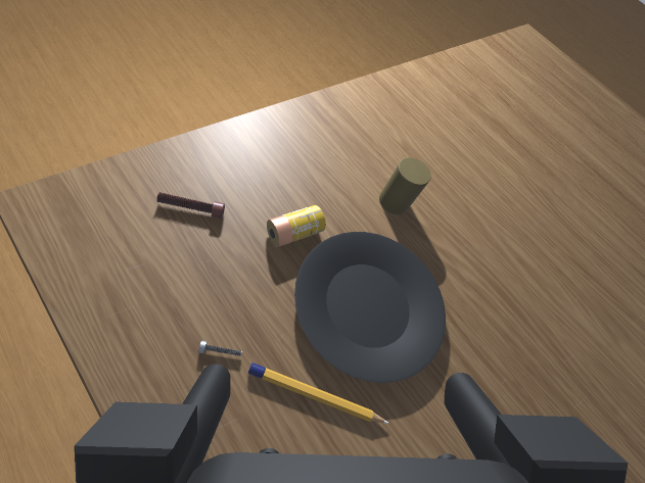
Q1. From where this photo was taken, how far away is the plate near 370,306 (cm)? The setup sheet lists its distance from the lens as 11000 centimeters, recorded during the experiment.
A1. About 43 centimeters, going by the photo. Is 11000 centimeters a typo?

